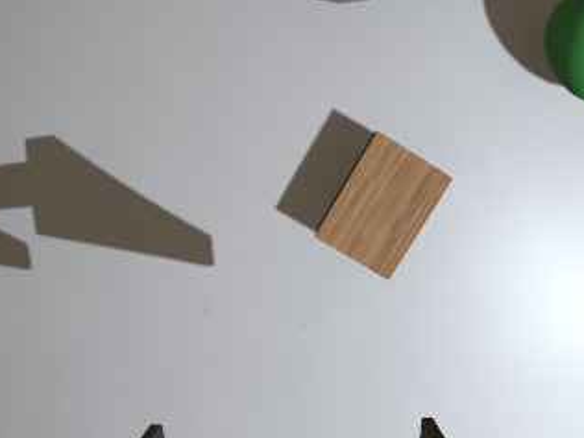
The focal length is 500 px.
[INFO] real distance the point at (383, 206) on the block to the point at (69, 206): 19.3cm
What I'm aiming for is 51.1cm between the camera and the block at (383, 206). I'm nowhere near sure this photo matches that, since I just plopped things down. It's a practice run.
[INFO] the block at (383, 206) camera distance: 25.1cm
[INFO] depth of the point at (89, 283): 30.4cm
